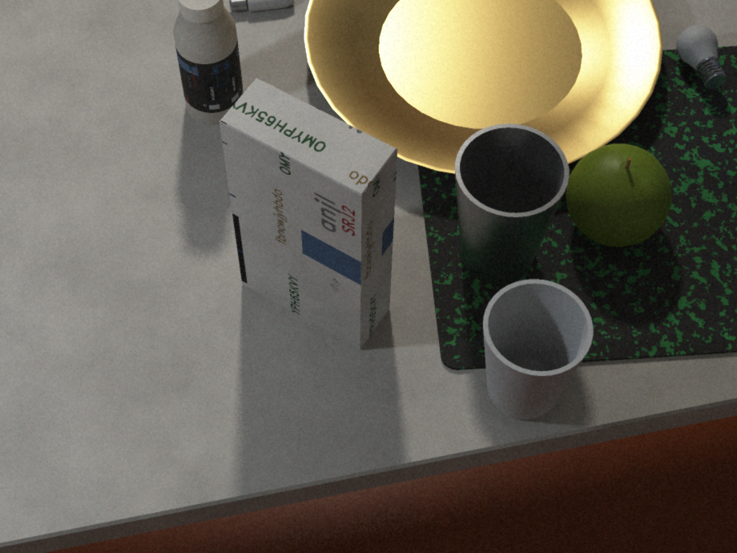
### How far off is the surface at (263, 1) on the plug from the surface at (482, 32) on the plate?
Around 17 cm

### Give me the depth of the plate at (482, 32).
Around 100.4 cm

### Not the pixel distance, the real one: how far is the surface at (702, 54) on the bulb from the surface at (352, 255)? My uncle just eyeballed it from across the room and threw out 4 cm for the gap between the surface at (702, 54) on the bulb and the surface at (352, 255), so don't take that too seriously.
Around 35.2 cm

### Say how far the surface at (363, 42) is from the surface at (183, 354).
Around 28.4 cm

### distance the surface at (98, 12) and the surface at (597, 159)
Around 40.9 cm

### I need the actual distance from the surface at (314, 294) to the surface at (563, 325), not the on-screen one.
Around 15.8 cm

